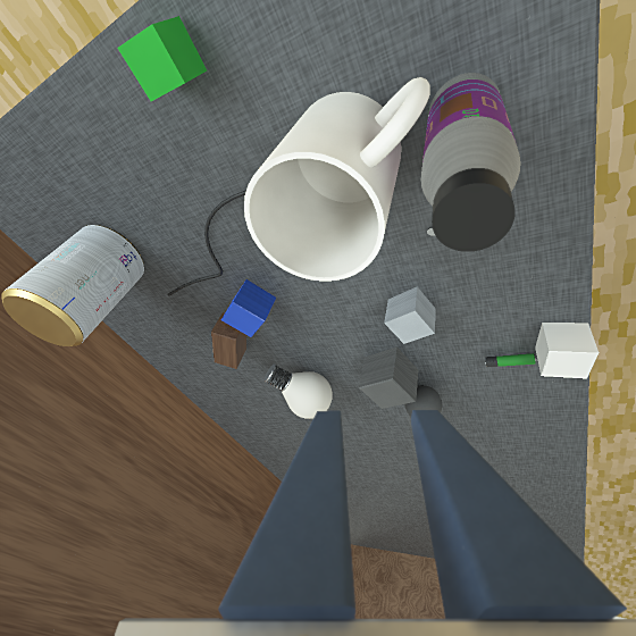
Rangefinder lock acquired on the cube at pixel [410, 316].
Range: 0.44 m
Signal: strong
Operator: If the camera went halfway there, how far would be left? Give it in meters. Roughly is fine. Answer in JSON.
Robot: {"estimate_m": 0.22}
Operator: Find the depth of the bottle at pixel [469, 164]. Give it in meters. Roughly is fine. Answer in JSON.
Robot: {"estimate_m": 0.2}
